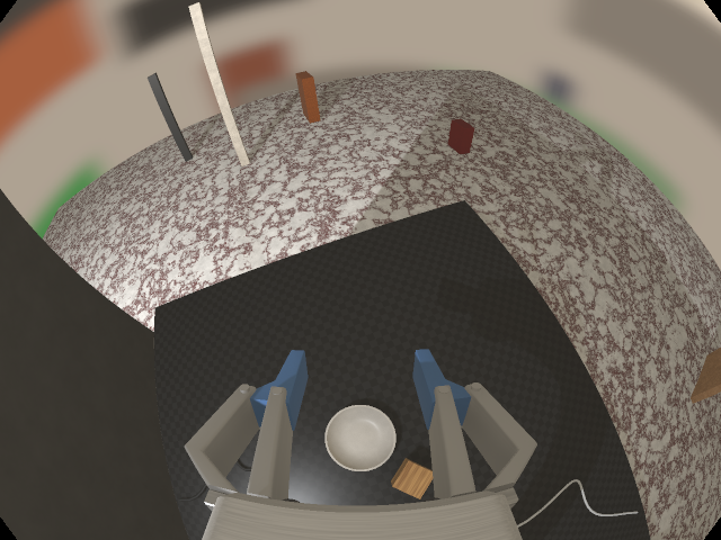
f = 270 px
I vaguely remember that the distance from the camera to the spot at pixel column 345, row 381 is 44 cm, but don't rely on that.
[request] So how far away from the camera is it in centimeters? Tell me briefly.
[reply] Approximately 41 cm.
